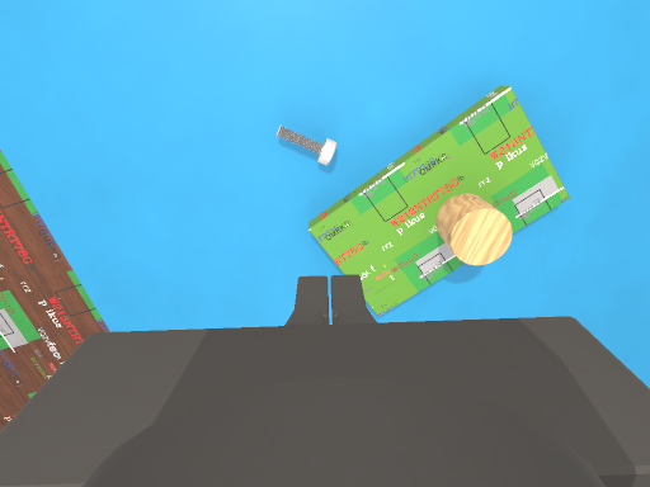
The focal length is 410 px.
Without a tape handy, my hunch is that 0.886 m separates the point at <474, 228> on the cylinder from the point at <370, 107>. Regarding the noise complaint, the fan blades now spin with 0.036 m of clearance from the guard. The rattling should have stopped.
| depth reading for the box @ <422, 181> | 0.309 m |
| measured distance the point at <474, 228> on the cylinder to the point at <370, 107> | 0.119 m |
